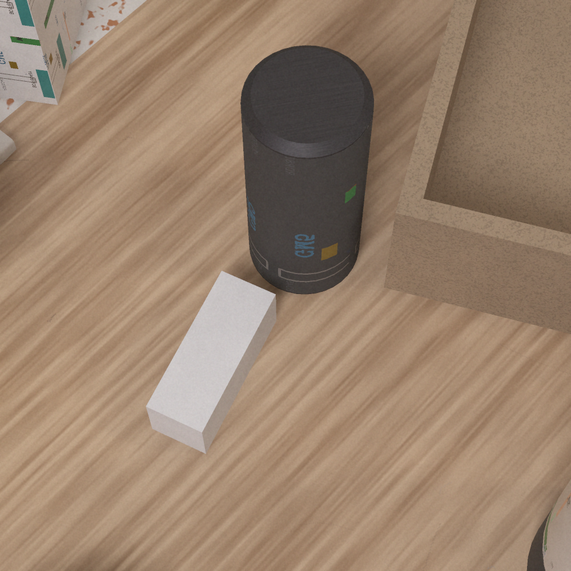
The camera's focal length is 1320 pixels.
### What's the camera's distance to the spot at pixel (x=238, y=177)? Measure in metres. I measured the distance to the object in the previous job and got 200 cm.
0.658 m or so.

